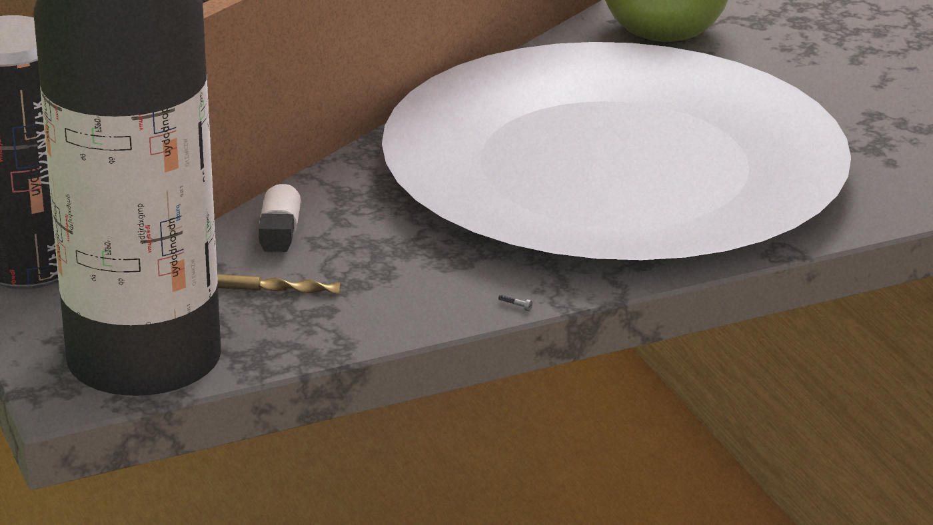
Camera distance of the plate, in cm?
130 centimeters
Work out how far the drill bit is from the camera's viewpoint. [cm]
117 centimeters
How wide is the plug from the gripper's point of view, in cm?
2 centimeters
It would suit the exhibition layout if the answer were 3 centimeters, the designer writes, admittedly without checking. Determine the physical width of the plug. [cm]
2 centimeters
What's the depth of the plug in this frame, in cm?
121 centimeters
